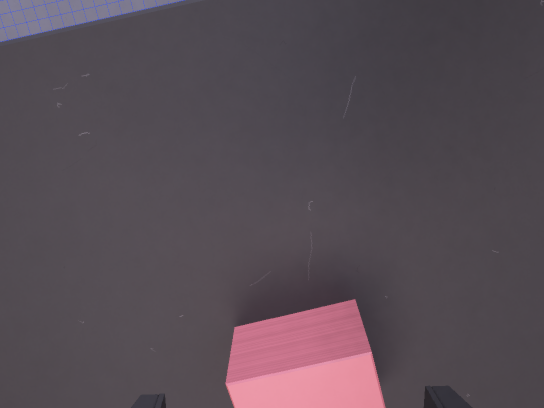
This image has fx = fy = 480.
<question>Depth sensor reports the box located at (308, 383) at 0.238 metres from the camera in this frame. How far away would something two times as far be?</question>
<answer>0.476 metres</answer>
